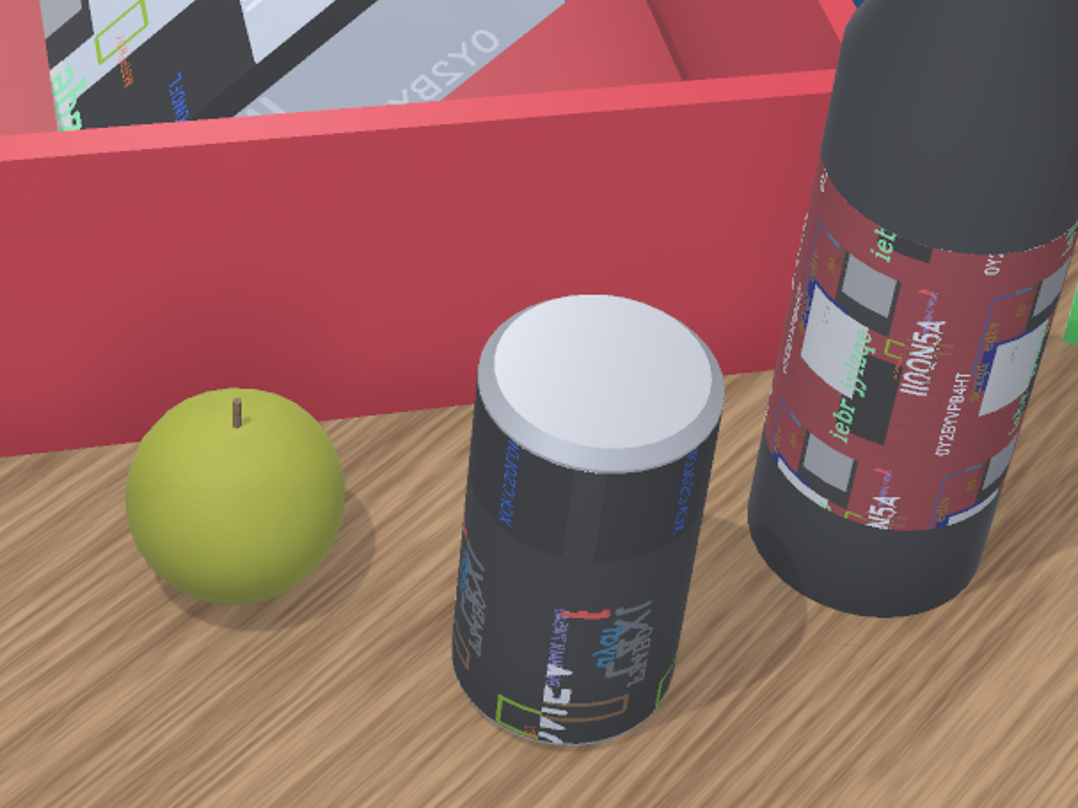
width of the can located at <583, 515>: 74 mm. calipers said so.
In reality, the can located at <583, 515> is 74 mm wide.
